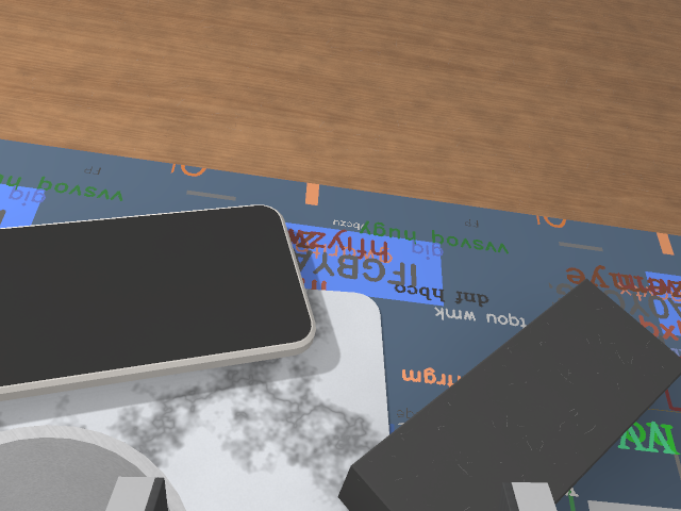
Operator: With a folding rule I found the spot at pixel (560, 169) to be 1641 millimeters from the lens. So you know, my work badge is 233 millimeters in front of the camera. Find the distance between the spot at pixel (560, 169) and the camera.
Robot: 1641 millimeters
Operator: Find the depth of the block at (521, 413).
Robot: approx. 260 millimeters
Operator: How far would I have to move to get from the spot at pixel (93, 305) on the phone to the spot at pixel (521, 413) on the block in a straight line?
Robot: approx. 162 millimeters
